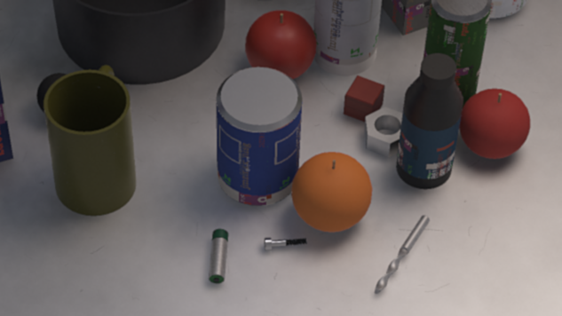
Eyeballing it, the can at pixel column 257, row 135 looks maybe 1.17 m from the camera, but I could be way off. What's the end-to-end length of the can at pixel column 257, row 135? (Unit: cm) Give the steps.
Depth ≈ 146.3 cm
Endpoints: (259, 67), (259, 205)
Apparent size = 205 - 67 = 138 px
Focal length ≈ 1660 px
Real size = depth · apparent size / focal length = 146.3 · 138 / 1660 = 12.2 cm
